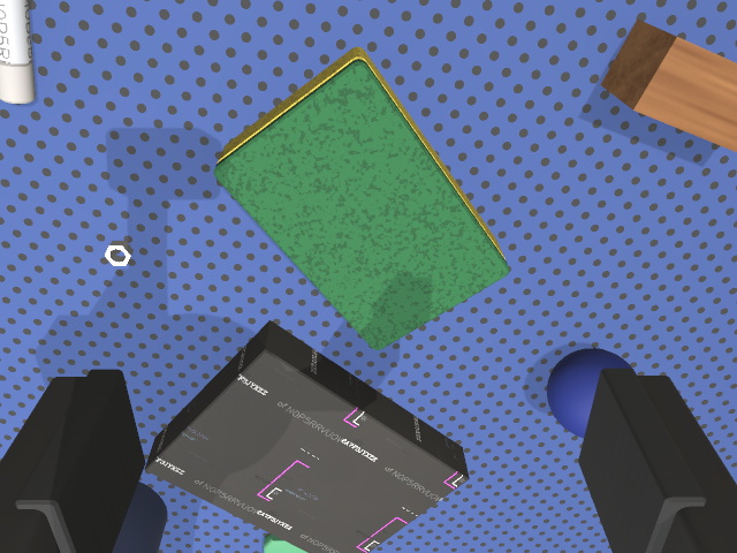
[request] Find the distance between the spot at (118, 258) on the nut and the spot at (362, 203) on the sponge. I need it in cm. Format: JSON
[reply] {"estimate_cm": 11.4}
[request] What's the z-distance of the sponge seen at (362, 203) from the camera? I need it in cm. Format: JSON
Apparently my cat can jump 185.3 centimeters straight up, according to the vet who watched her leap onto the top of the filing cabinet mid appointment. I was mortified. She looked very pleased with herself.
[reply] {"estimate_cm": 24.1}
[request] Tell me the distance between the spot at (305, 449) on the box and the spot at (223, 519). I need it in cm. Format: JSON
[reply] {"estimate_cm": 9.8}
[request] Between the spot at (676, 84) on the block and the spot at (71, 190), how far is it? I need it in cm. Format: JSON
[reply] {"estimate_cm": 23.2}
